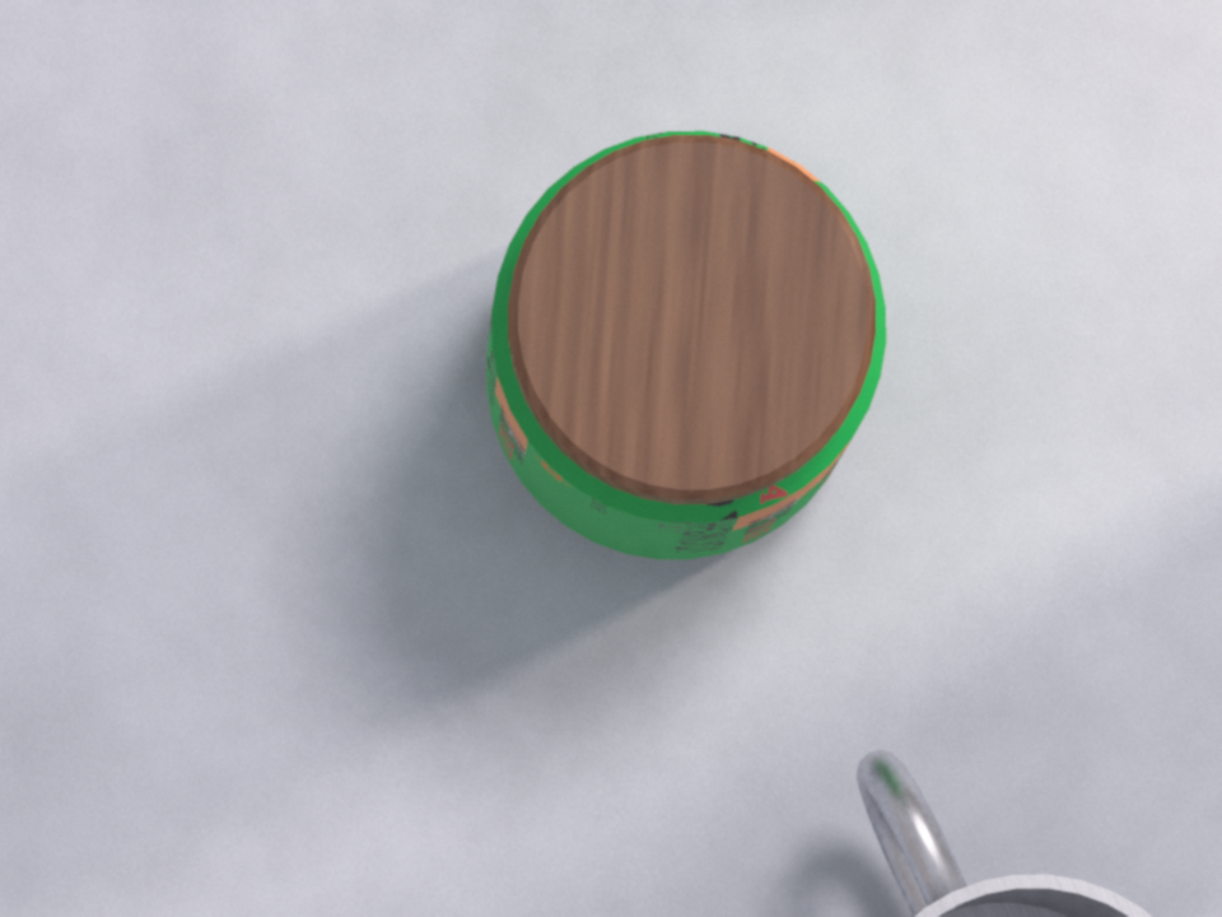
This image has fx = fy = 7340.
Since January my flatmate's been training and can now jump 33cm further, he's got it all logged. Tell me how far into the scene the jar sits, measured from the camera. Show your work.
Actual size ≈ 8.6 cm
Edges: (509, 246), (849, 440)
Size in the image = √((849 − 509)² + (440 − 246)²) = 391 px
Distance = focal length × actual size / size in the image = 7340 × 8.6 / 391 = 161.4 cm
